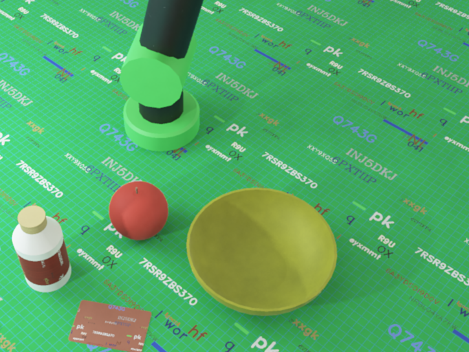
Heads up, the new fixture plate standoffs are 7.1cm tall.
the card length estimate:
8.6cm
